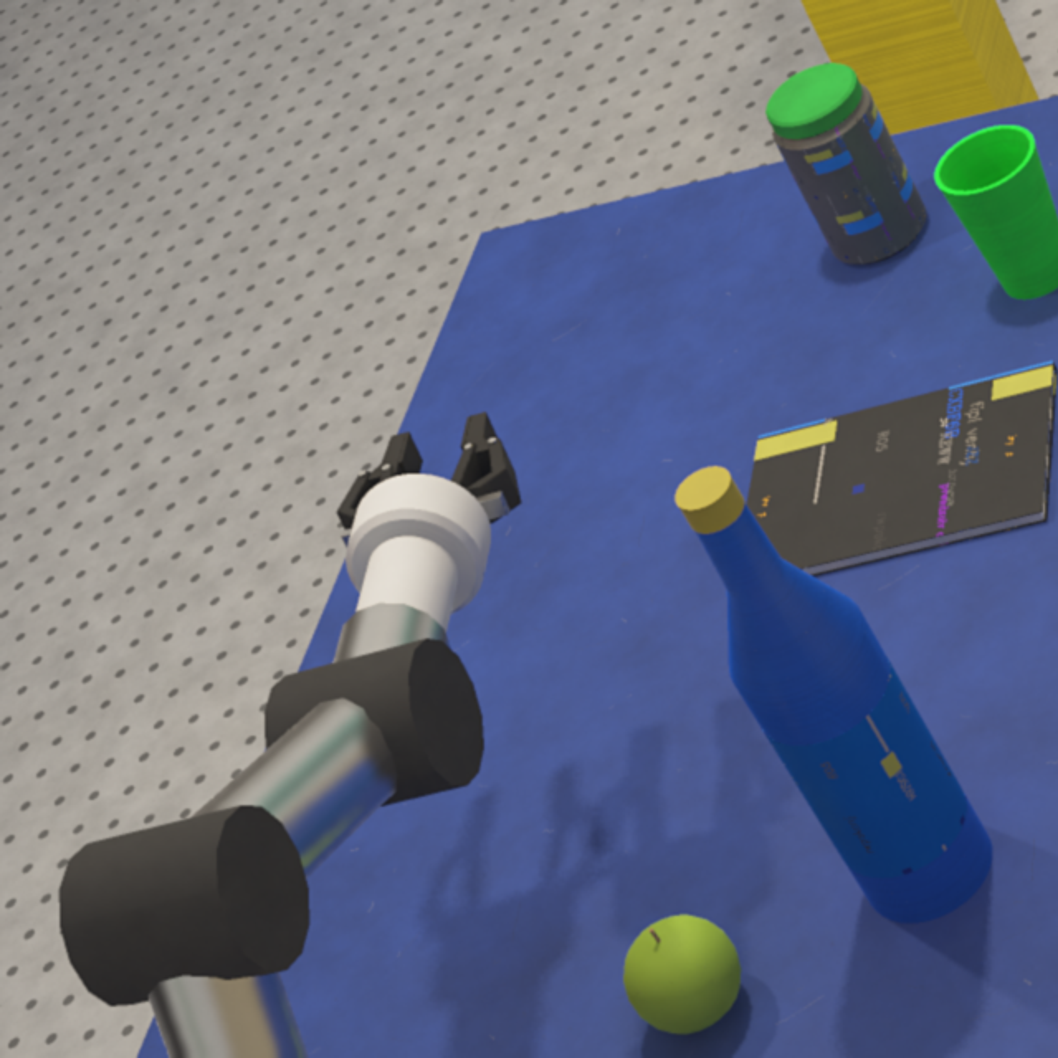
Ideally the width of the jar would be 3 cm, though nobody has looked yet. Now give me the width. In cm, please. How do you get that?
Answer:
Depth ≈ 200.2 cm
Opposite edges: (799, 187), (894, 140)
Span in pixels = √((894 − 799)² + (187 − 140)²) = 106 px
Focal length ≈ 2880 px
Real span = depth × span in pixels ÷ focal length = 200.2 × 106 ÷ 2880 = 7.4 cm
